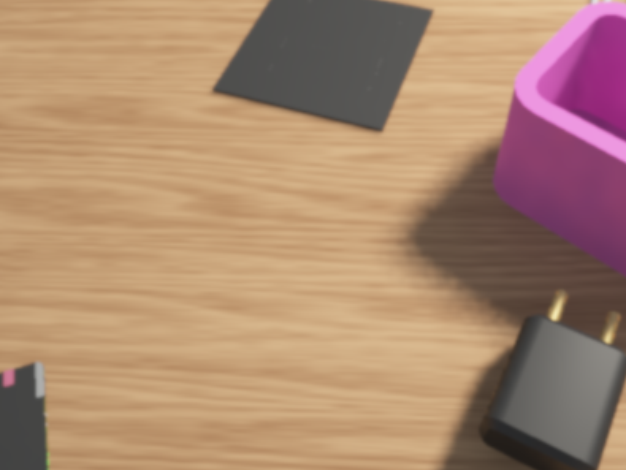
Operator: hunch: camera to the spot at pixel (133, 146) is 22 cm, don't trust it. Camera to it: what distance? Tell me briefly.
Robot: About 30.4 cm.
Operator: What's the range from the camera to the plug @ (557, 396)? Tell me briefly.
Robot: Estimated at 19.9 cm.
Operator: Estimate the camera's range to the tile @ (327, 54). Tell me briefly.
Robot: The tile @ (327, 54) sits about 32.1 cm away.
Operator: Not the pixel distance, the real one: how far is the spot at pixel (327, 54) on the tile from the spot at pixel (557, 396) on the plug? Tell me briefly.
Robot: That's roughly 20 cm.
